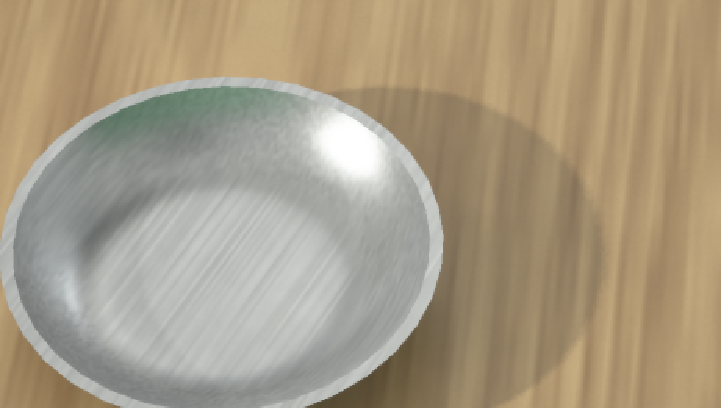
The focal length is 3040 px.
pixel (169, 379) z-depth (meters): 0.68
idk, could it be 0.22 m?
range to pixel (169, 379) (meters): 0.68
